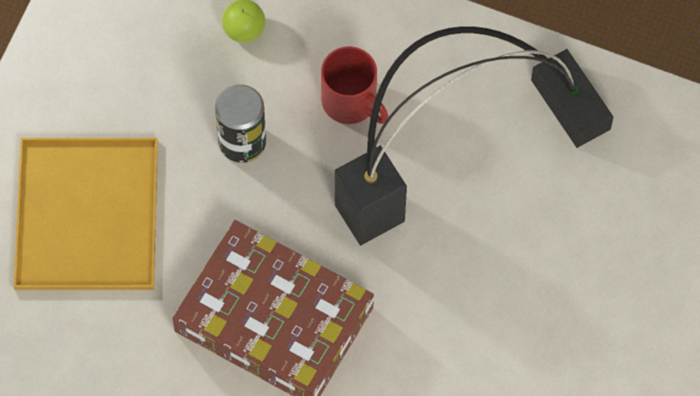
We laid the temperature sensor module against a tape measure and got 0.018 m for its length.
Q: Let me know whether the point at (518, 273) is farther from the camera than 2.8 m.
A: Yes.
